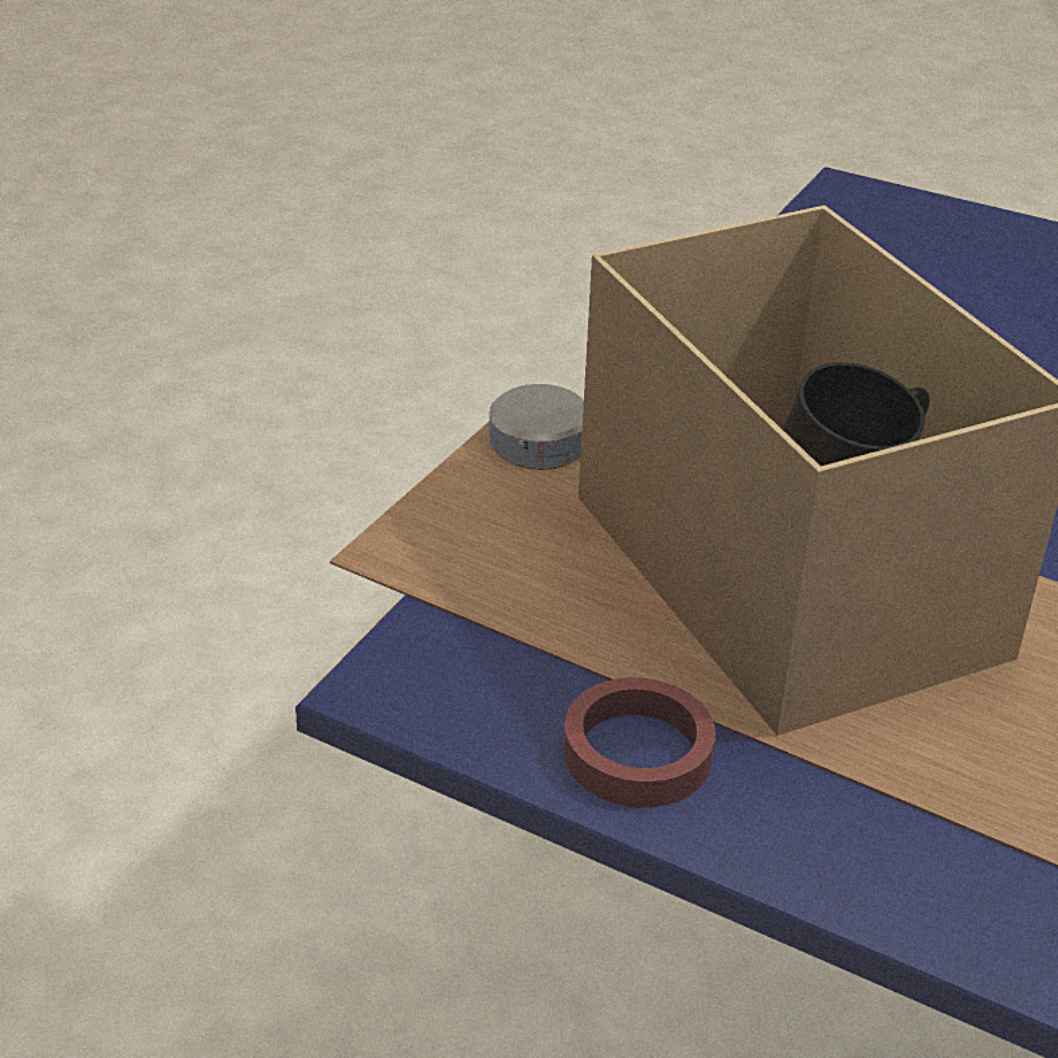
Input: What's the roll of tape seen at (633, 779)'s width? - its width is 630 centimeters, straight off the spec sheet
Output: 630 centimeters can't be right. It looks like about 9.8 centimeters.
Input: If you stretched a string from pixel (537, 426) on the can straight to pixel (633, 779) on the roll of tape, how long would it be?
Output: About 39.3 centimeters apart.
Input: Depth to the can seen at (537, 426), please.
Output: 143.1 centimeters, roughly.
